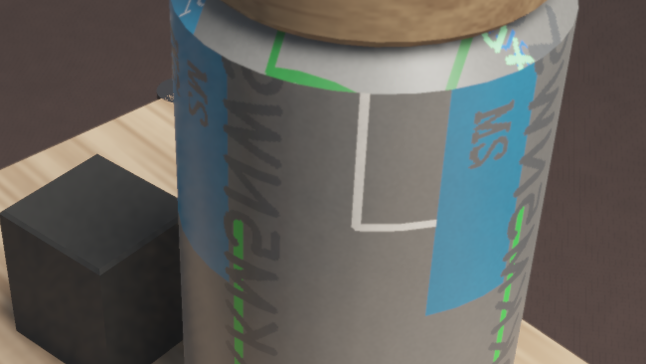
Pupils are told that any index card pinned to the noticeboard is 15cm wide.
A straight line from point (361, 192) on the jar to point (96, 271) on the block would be 9.4cm long.
